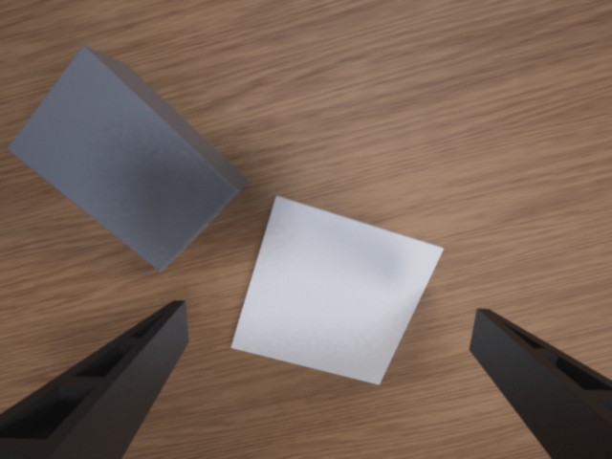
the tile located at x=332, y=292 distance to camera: 139 mm.
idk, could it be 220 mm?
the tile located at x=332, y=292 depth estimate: 139 mm.
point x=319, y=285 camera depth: 138 mm.
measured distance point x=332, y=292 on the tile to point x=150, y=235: 79 mm.
